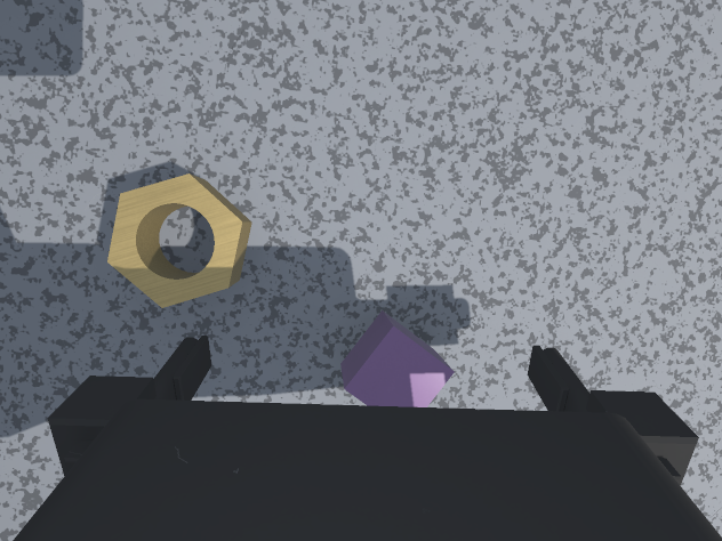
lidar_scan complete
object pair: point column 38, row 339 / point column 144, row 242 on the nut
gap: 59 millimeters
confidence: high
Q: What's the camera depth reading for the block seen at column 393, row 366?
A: Relative to the camera, the block seen at column 393, row 366 sits at a depth of 147 millimeters.
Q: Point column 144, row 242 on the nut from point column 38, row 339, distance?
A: Straight-line distance, point column 144, row 242 on the nut to point column 38, row 339: 59 millimeters.
